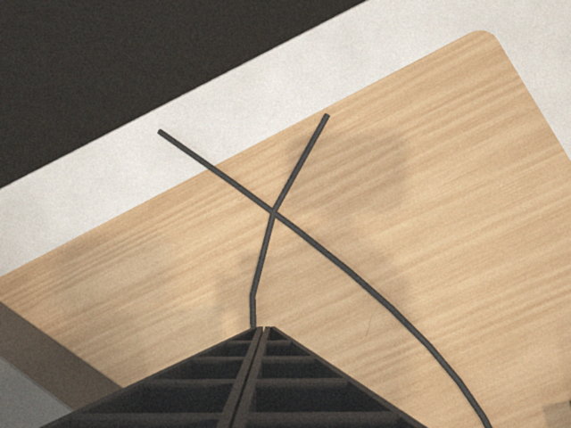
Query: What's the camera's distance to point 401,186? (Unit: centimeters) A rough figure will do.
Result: 22 centimetres
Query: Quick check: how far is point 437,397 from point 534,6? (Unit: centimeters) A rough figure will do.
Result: 22 centimetres
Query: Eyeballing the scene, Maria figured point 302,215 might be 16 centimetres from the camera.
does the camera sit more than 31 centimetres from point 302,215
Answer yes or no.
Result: no
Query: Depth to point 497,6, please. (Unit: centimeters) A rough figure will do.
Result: 22 centimetres
